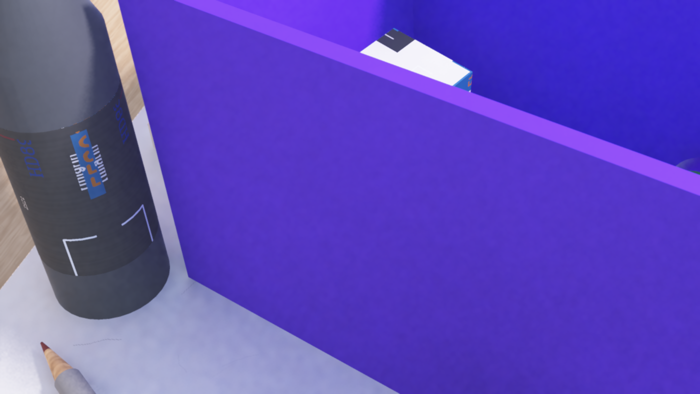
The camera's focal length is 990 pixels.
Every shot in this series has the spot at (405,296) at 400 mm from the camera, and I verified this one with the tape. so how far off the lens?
400 mm
